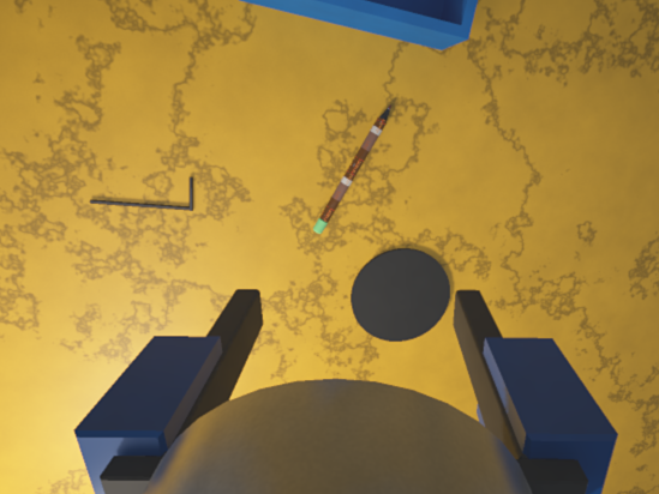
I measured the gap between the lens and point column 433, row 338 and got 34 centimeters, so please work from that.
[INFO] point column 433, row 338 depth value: 34 centimeters
